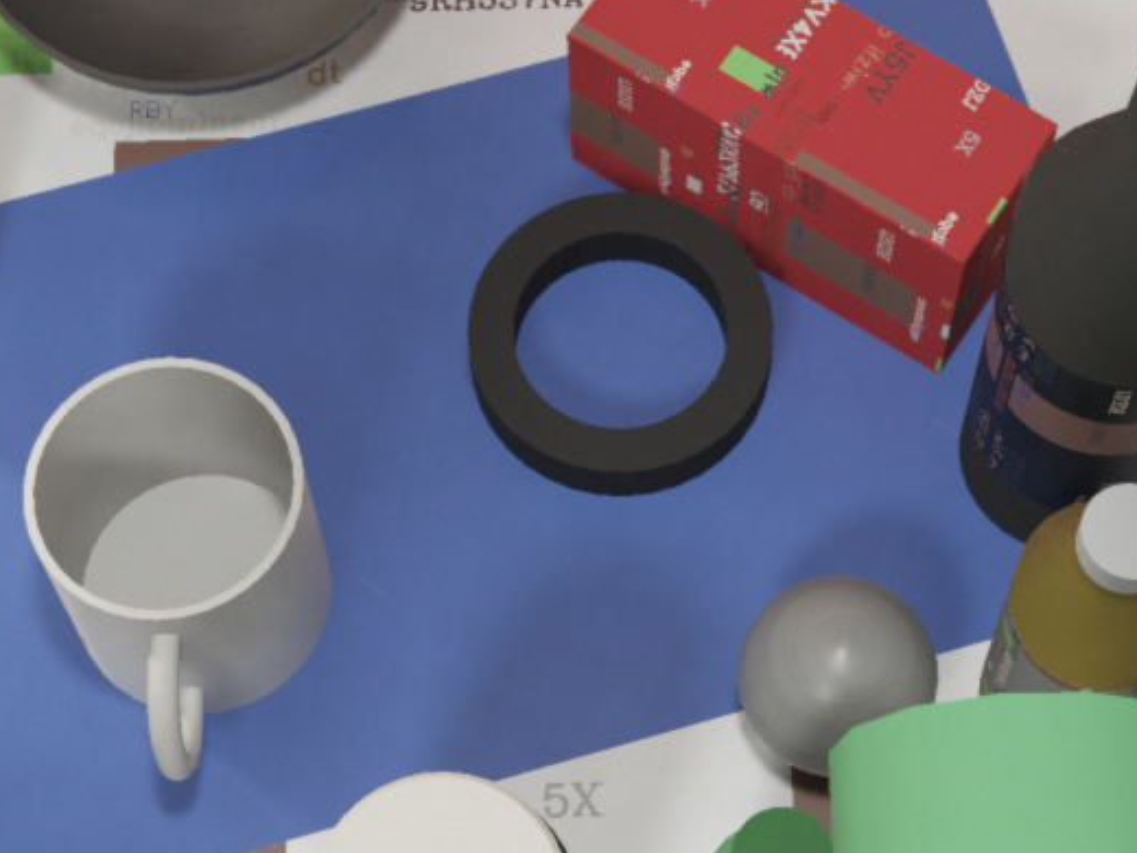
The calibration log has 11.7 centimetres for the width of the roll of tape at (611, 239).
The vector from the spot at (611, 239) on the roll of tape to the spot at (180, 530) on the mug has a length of 20.3 centimetres.
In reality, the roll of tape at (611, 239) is 11.7 centimetres wide.
